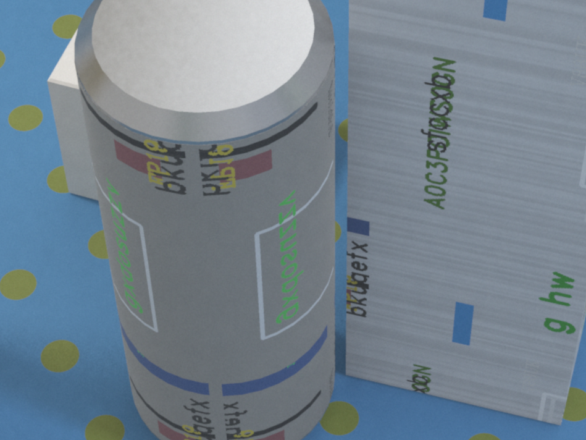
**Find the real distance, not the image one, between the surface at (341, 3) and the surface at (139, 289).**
~7.1 inches

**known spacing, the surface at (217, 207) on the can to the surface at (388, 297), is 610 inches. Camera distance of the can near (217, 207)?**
I'd say 14 inches.

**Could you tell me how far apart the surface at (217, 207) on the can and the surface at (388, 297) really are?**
610 inches can't be right. It looks like about 3.2 inches.

